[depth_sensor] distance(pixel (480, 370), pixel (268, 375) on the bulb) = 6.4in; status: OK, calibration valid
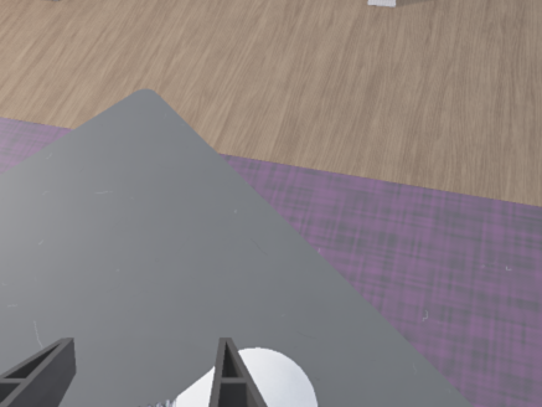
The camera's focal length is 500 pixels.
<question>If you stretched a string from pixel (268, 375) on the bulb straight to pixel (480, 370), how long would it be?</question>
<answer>6.4in</answer>
